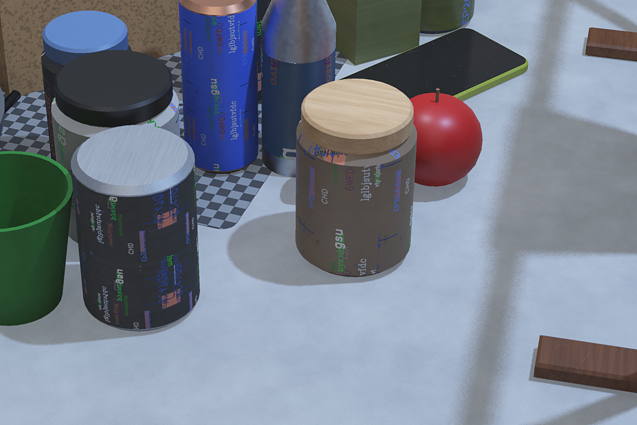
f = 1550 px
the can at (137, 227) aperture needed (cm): 7.3
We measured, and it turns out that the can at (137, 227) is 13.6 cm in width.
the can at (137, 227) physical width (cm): 13.6
